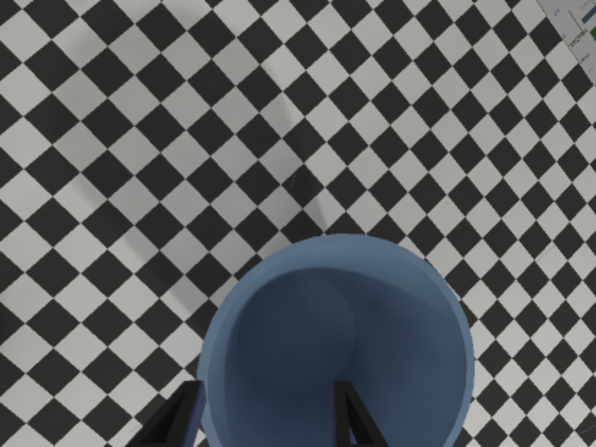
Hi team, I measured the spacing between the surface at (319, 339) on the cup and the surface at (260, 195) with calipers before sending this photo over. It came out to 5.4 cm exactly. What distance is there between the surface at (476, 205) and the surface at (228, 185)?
approx. 9.3 cm
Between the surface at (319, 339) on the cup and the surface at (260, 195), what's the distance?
5.4 cm
